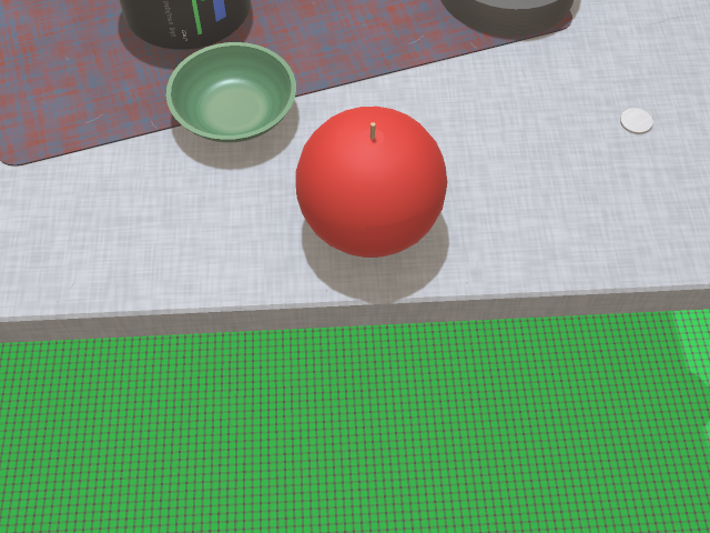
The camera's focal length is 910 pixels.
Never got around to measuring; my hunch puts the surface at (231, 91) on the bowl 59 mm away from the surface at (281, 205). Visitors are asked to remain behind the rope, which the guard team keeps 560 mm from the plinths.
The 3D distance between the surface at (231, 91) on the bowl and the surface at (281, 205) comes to 92 mm.
